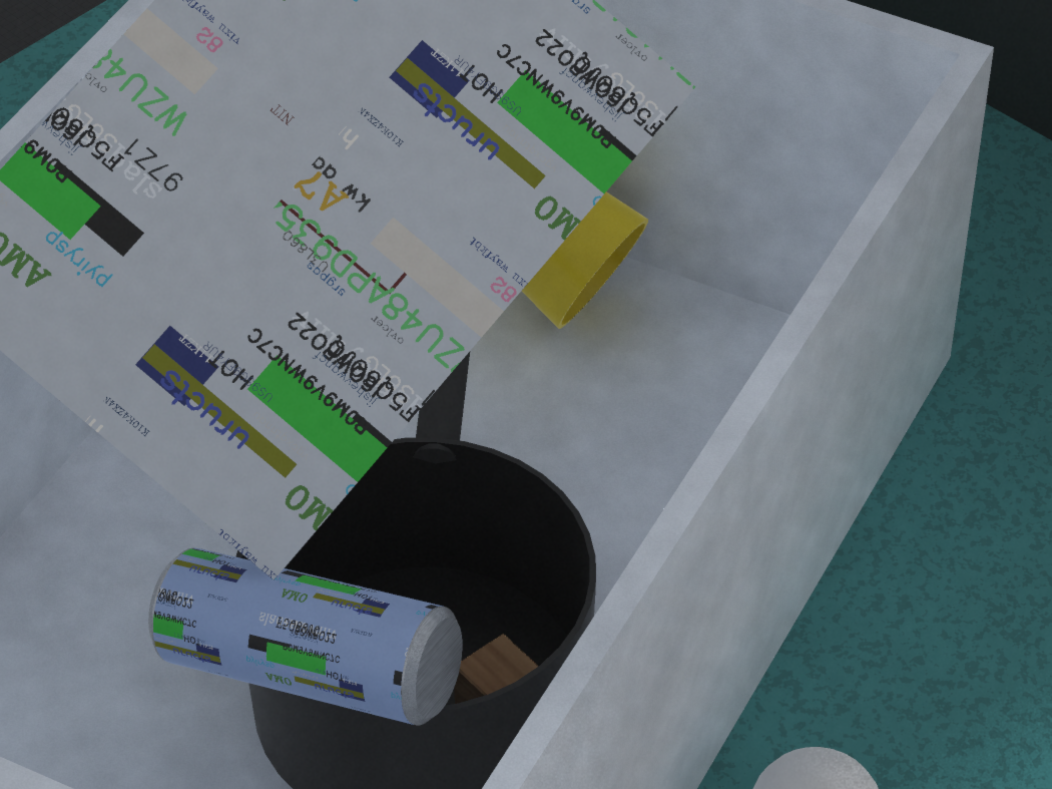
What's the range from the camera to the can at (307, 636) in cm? 126
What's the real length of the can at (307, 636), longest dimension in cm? 14
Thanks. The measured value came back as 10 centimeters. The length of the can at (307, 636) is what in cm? 10
